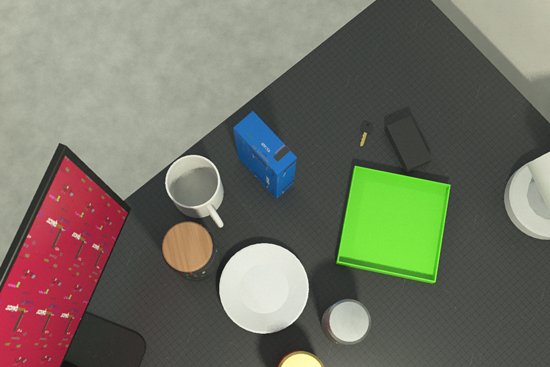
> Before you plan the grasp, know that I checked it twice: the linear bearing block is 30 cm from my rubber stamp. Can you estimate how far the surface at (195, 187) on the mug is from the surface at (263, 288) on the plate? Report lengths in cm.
The distance is about 20.7 cm.
